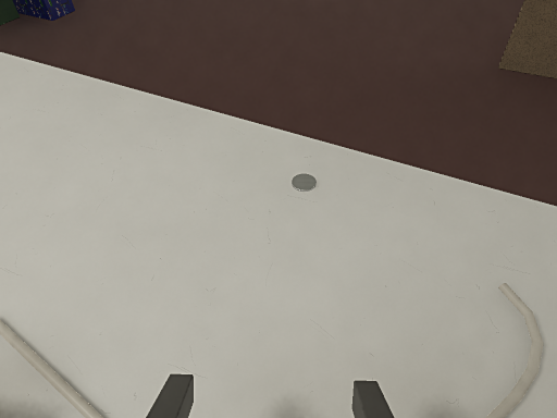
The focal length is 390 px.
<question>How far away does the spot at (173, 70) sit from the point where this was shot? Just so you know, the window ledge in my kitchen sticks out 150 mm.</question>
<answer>Approximately 1827 mm.</answer>
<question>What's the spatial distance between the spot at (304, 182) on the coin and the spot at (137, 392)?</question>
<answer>It comes to 199 mm.</answer>
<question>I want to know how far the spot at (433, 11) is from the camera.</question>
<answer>About 2236 mm.</answer>
